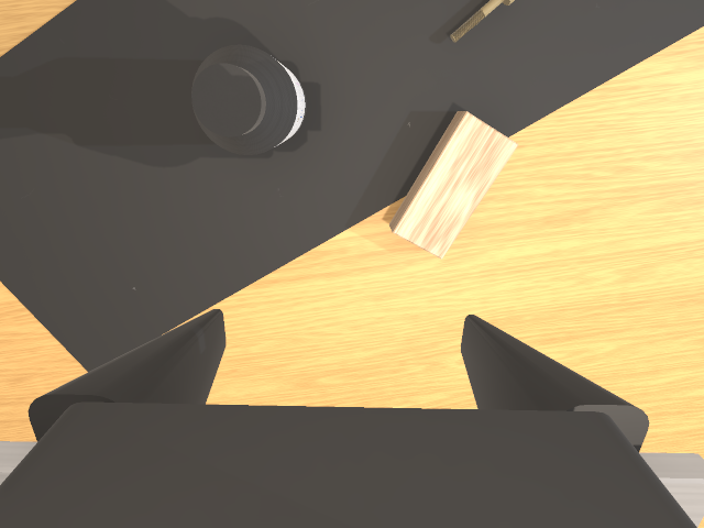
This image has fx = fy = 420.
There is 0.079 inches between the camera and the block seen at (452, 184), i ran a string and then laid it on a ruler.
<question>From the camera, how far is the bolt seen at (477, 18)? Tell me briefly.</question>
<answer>Depth: 10.6 inches.</answer>
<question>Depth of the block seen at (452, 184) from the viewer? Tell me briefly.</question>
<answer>About 11.5 inches, going by the photo. Is 0.079 inches a typo?</answer>
